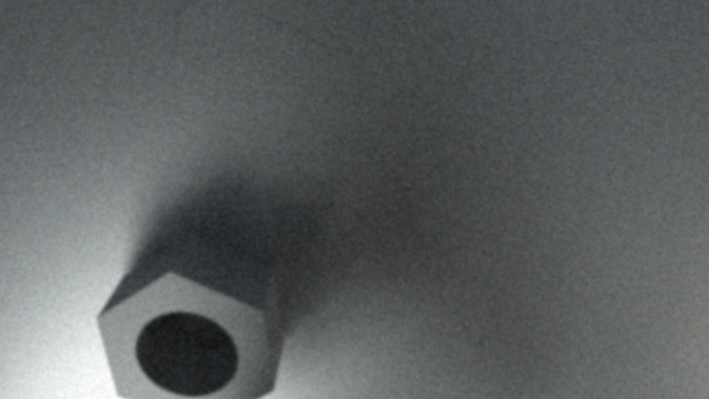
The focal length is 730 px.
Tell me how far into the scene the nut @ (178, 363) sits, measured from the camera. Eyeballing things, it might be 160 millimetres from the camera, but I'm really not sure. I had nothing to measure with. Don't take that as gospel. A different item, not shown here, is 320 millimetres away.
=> Roughly 152 millimetres.
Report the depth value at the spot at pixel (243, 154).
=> Roughly 141 millimetres.
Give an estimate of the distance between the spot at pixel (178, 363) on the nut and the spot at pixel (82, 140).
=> Roughly 50 millimetres.
